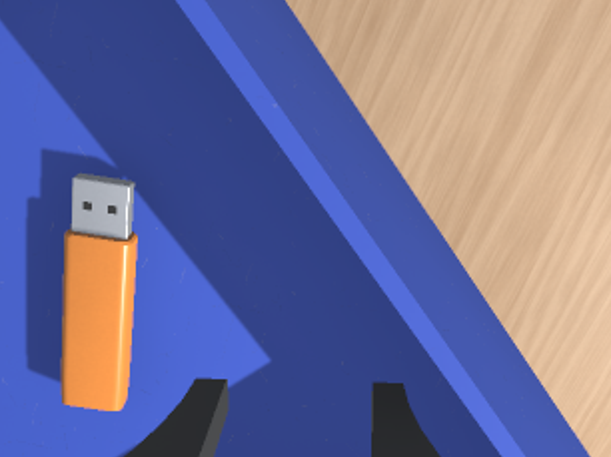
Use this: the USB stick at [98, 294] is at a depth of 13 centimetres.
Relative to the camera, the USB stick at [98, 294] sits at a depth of 13 centimetres.
